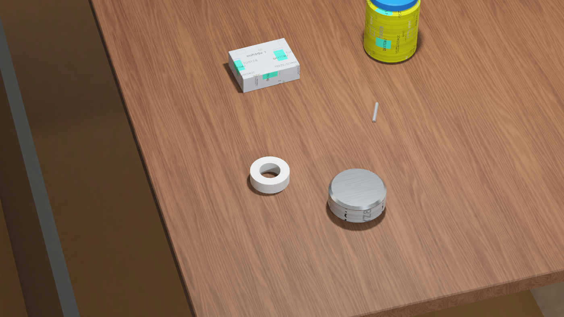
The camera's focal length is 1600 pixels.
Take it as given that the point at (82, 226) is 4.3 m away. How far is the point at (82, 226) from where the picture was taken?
4.3 m

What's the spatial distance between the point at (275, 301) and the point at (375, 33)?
~0.7 m

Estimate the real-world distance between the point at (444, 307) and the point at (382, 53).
~0.6 m

